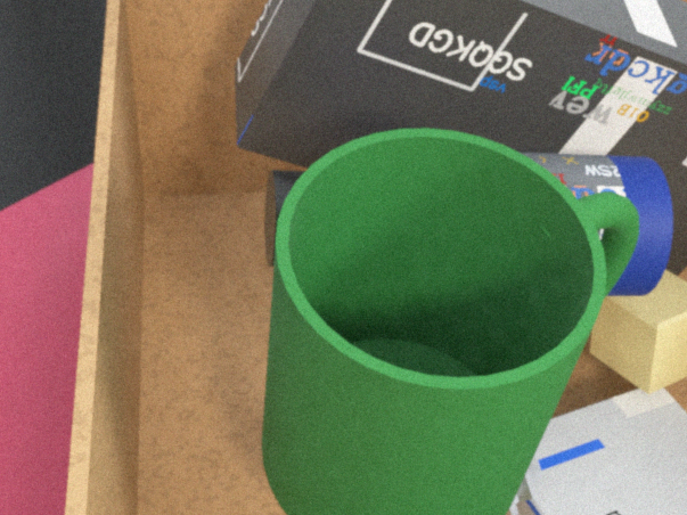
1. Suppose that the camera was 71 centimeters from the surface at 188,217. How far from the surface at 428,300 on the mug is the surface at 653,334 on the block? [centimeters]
roughly 12.9 centimeters
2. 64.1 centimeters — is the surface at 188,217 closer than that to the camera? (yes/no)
no
